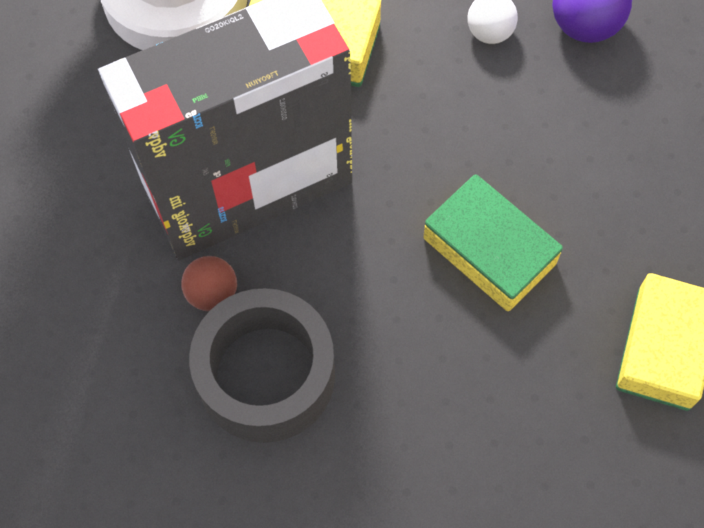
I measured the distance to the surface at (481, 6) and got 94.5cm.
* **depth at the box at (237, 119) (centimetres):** 75.5
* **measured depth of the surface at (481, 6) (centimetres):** 94.5
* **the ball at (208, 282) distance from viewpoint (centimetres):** 84.4
